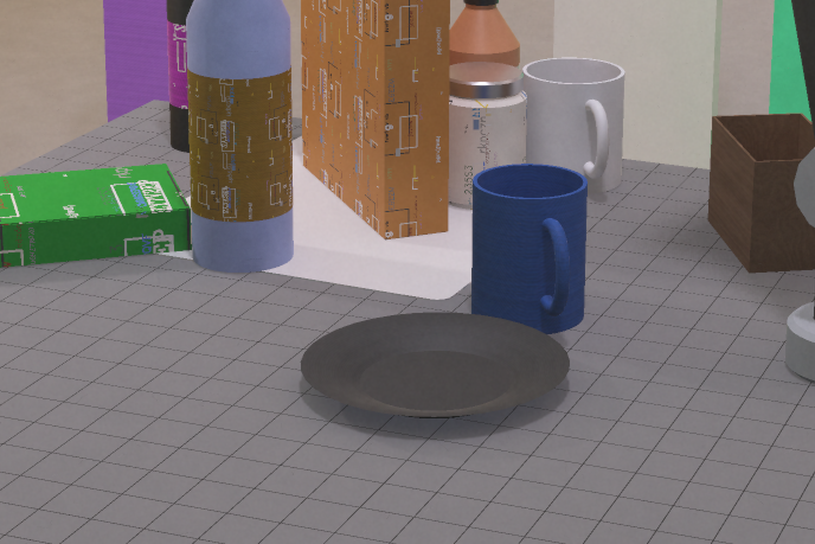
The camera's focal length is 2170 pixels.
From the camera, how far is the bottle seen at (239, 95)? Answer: 158 cm
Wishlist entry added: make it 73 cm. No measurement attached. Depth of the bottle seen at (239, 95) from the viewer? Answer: 158 cm
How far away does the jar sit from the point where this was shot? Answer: 175 cm
